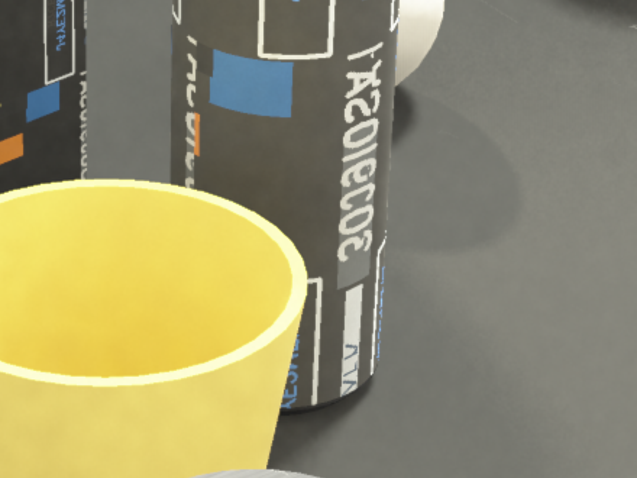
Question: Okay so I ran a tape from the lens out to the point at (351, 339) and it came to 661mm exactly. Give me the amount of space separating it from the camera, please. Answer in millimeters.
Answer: 661

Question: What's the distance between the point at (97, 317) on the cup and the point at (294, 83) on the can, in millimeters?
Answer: 69

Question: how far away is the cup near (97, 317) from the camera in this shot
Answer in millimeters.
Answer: 612

